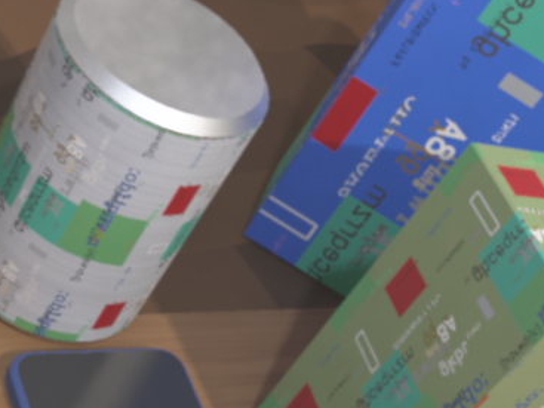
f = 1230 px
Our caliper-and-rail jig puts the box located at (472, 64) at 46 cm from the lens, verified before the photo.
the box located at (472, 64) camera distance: 46 cm
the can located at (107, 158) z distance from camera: 37.6 cm
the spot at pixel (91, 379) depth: 41.8 cm
